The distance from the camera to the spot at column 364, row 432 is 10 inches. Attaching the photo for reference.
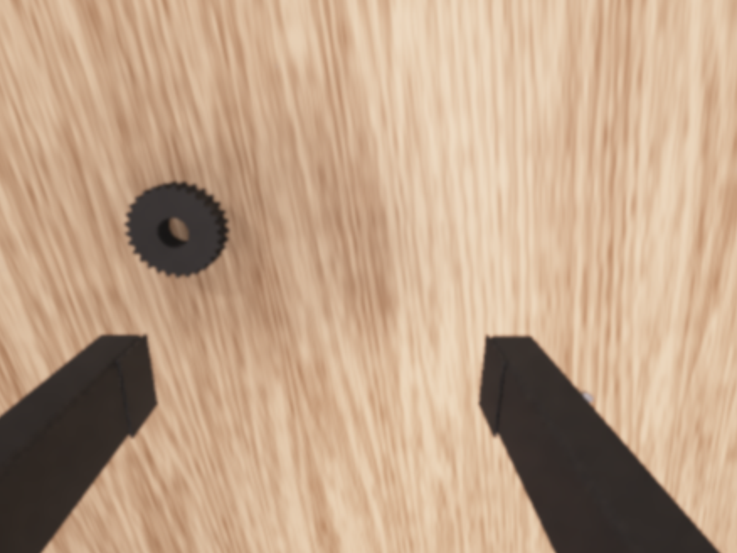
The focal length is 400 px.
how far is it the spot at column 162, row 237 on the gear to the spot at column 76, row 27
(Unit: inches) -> 3.9
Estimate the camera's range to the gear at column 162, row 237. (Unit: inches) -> 7.7
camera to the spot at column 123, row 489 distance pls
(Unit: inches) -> 10.5
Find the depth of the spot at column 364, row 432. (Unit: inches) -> 10
